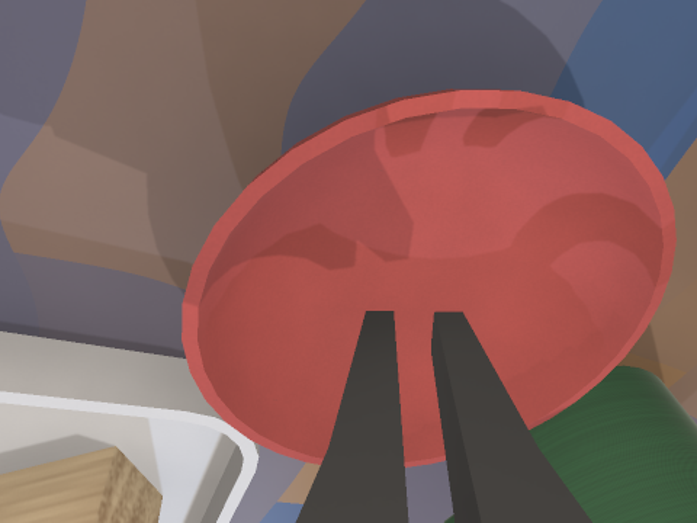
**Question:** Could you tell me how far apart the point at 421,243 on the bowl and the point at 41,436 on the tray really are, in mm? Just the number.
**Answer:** 132

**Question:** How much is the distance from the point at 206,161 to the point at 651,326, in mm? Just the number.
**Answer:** 162

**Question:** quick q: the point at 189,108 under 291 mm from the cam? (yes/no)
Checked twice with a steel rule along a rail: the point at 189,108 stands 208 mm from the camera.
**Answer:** yes

